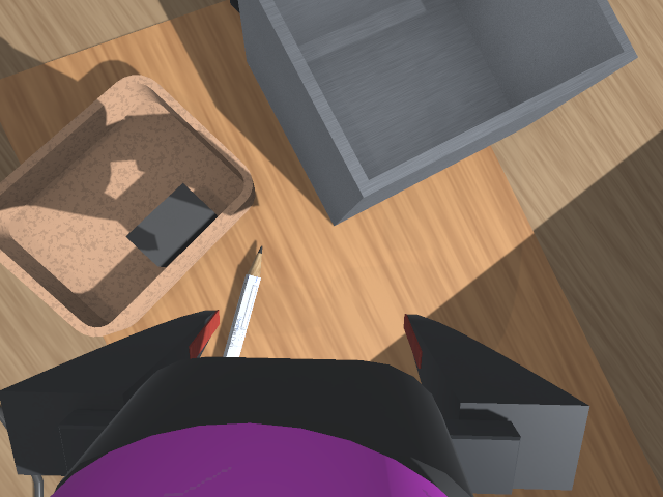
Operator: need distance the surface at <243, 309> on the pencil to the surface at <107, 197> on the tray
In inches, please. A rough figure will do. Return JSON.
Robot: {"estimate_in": 4}
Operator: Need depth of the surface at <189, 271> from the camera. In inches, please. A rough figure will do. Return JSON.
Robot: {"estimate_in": 9}
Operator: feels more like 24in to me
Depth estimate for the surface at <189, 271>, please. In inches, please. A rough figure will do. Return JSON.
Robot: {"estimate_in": 9}
